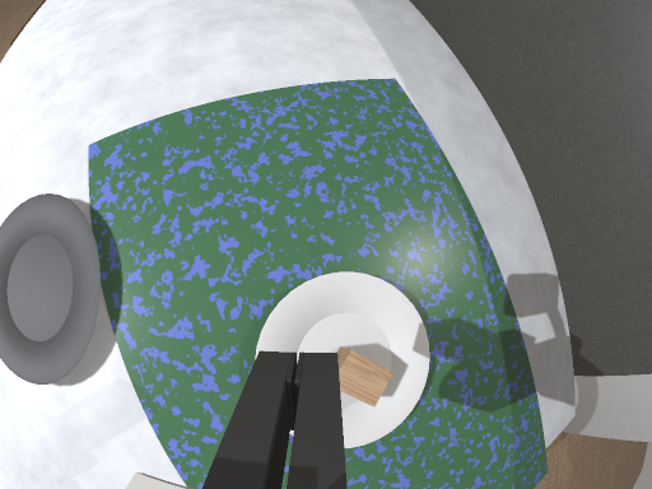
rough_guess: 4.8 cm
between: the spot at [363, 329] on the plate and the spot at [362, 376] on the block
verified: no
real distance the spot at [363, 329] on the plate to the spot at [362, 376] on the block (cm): 4.5
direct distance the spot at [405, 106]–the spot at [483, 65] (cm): 41
